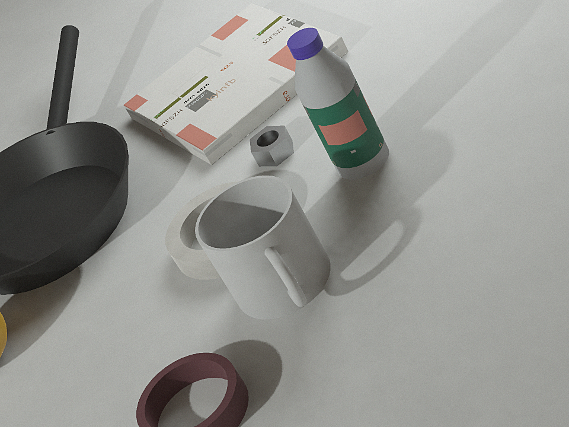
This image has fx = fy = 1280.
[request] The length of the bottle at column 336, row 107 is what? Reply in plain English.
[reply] 155 millimetres.
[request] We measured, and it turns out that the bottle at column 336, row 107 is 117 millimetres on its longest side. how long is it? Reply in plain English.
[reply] It's 117 millimetres, as stated.
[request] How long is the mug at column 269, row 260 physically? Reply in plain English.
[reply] 95 millimetres.
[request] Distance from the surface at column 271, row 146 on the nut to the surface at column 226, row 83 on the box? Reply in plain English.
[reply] I get 114 millimetres.
